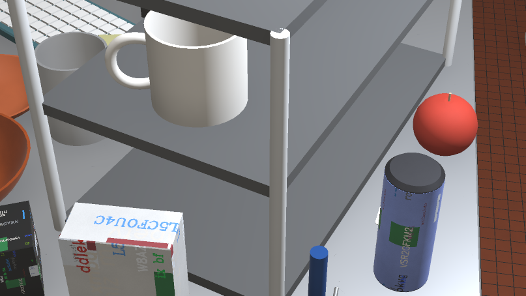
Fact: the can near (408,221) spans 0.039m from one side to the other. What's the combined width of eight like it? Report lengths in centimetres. 31.2
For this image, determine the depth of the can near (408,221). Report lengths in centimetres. 55.6
